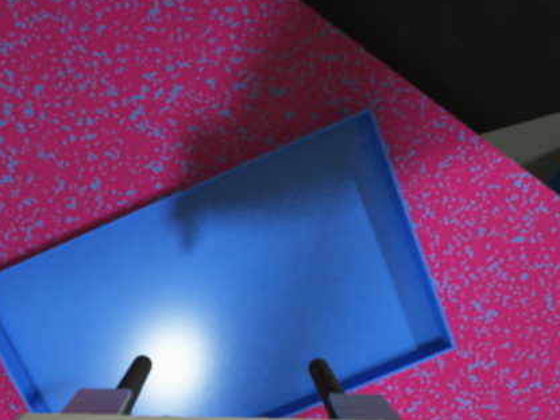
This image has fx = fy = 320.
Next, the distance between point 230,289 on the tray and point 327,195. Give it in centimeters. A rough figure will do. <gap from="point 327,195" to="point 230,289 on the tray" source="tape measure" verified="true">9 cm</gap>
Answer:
9
